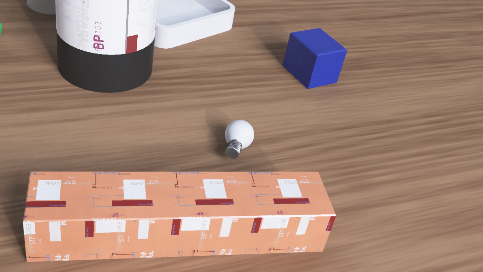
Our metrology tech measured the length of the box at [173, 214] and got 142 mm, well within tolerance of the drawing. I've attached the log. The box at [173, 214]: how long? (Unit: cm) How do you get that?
Physical span = 14.2 cm (your figure)
Answer: 14.2 cm
